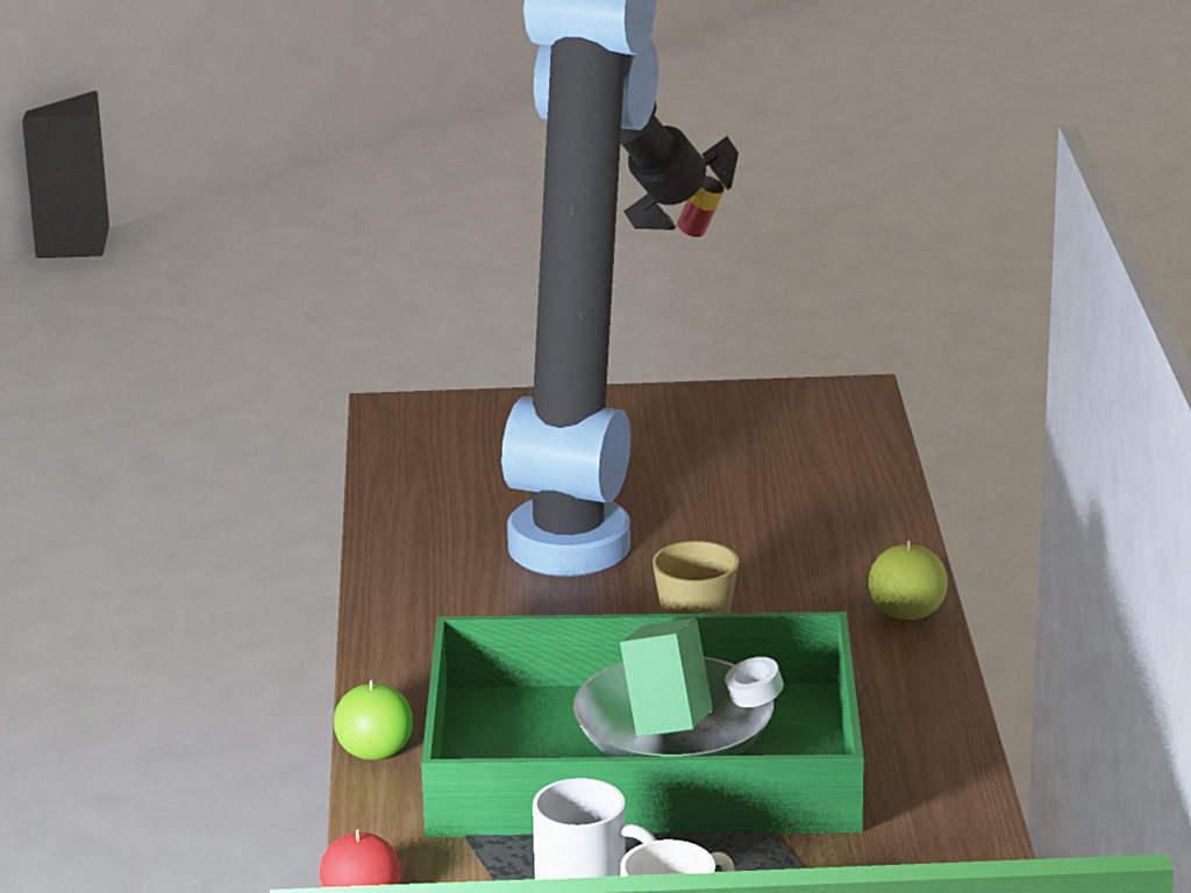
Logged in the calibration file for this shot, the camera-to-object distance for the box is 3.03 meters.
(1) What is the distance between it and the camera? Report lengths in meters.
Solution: 3.03 meters.
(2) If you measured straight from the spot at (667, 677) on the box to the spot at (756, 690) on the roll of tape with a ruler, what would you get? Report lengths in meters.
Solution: Approximately 0.09 meters.
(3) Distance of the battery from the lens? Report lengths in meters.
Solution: Approximately 3.69 meters.
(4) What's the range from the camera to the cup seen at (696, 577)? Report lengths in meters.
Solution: Approximately 3.3 meters.
